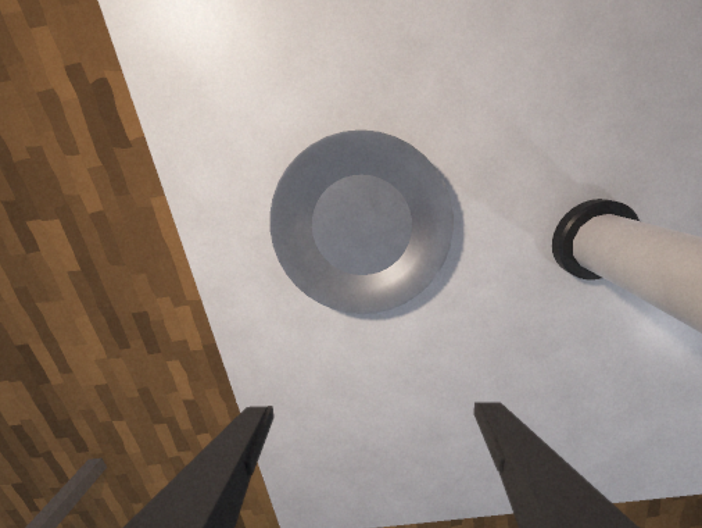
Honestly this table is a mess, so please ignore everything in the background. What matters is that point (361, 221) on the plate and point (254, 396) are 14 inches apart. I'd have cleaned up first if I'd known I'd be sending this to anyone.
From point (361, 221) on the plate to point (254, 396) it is 14 inches.
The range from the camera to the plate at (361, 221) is 19.9 inches.
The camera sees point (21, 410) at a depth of 67.3 inches.
